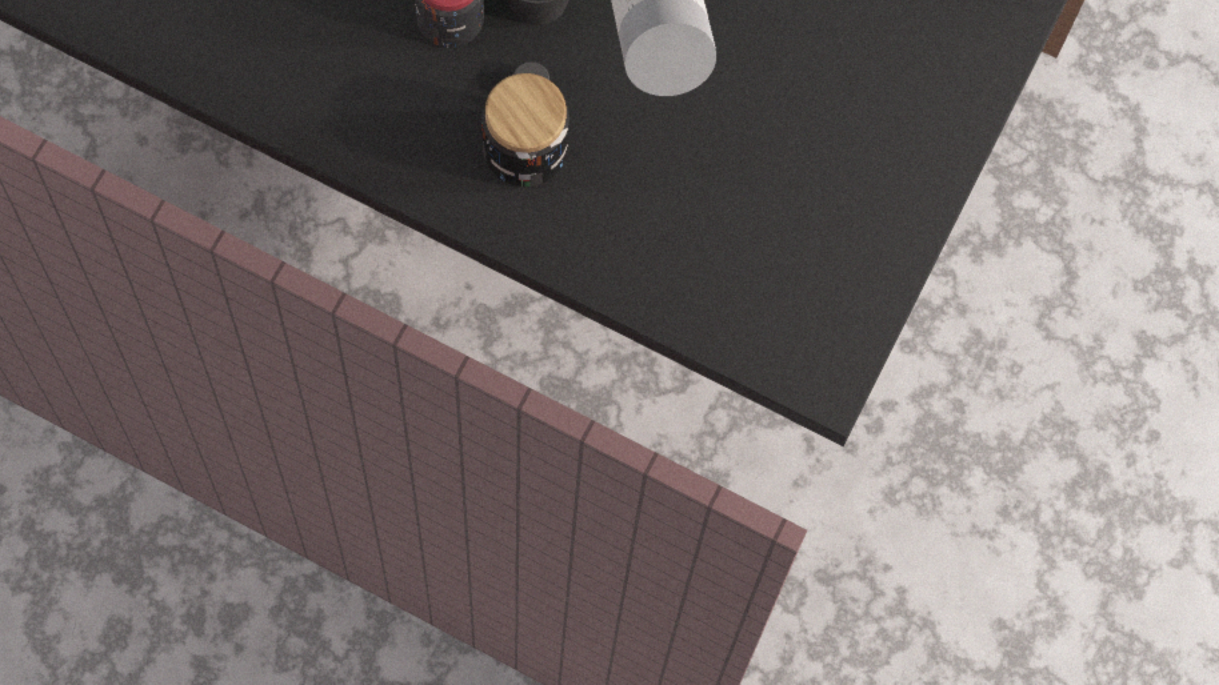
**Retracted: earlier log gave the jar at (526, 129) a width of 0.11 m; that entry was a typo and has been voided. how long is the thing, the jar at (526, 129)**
0.11 m end to end.

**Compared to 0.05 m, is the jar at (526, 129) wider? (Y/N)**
Y

